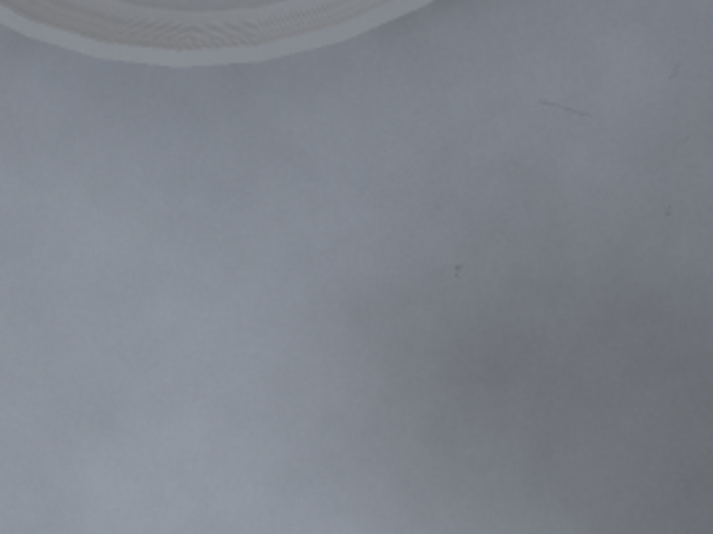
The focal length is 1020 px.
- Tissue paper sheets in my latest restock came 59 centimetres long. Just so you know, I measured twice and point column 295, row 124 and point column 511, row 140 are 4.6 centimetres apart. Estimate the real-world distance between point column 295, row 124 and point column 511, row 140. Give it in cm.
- 4.6 centimetres.
